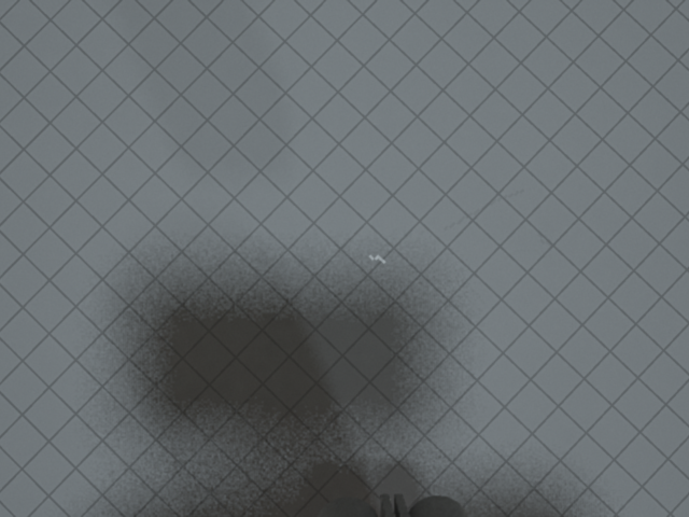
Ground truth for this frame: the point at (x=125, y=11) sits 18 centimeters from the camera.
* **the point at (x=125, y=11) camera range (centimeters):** 18
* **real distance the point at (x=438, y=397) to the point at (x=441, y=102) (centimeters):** 6.8
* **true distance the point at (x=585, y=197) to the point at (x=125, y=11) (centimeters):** 11.5
